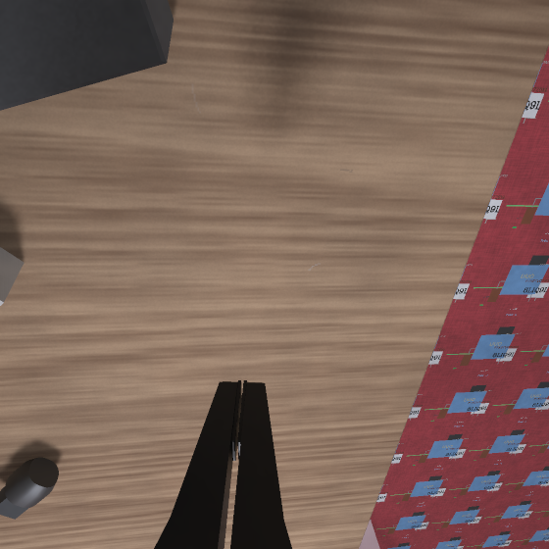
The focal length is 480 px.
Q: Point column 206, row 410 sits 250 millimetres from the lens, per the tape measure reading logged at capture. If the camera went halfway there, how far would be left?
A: It works out to 125 millimetres.
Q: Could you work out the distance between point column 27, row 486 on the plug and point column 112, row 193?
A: 160 millimetres
